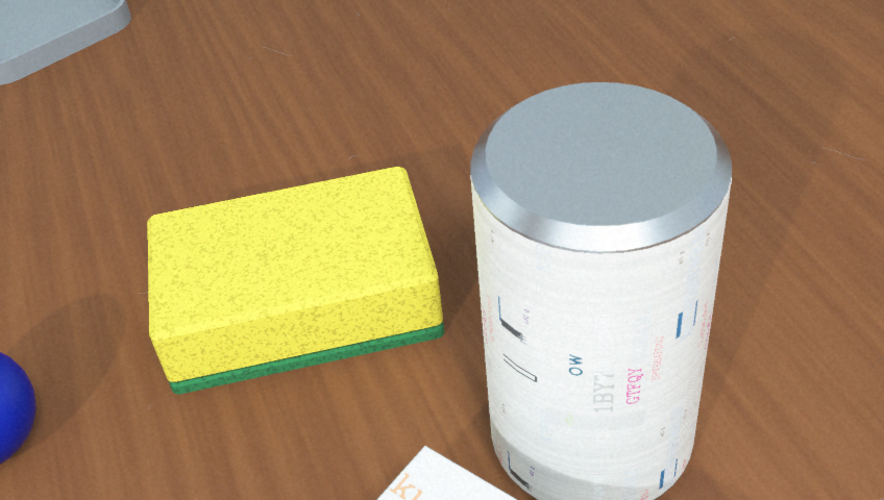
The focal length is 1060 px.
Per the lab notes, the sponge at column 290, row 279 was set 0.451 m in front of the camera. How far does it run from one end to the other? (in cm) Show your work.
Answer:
Depth = 45.1 cm, as given
Opposite edges: (149, 308), (428, 248)
Size in pixels = √((428 - 149)² + (308 - 248)²) = 285 px
Physical size = depth · size in pixels / focal length = 45.1 · 285 / 1060 = 12.1 cm
